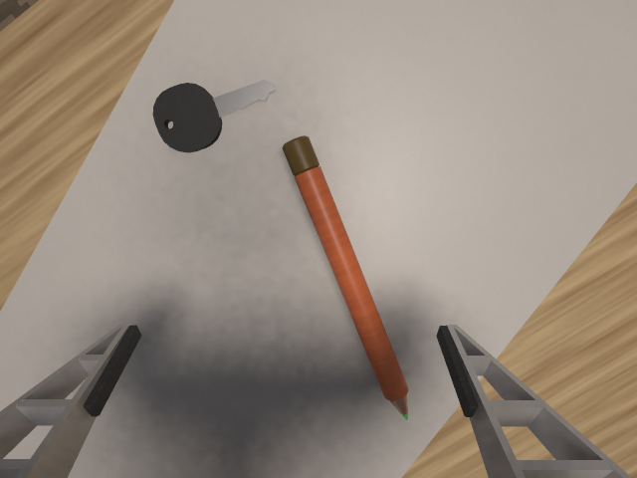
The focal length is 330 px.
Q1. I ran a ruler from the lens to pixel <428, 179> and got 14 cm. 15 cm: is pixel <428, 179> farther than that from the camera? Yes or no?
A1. No.

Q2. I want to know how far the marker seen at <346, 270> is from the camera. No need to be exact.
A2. 13 cm from the camera.

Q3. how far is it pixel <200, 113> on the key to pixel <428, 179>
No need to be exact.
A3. I get 10 cm.

